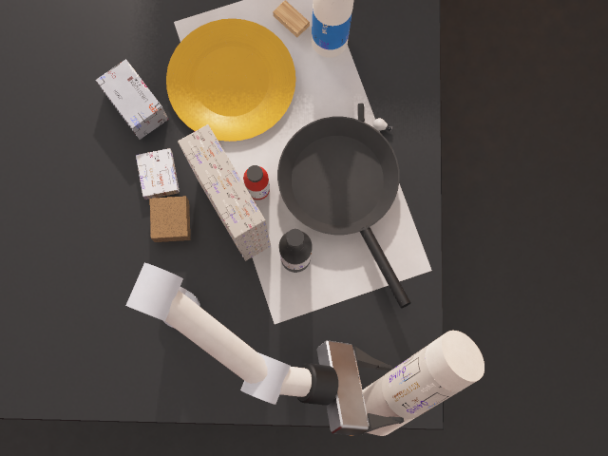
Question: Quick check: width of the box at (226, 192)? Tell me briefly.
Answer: In reality, the box at (226, 192) is 0.06 m wide.

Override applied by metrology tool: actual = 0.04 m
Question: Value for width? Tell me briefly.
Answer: The true width of the box at (226, 192) is 0.04 m.

